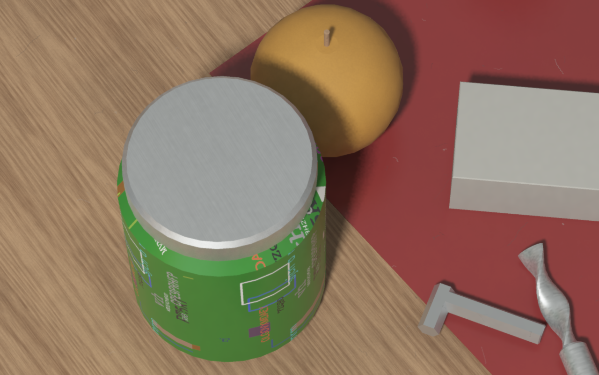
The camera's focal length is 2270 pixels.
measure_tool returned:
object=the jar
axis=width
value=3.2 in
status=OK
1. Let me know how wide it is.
3.2 in
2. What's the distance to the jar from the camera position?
approximately 34.8 in
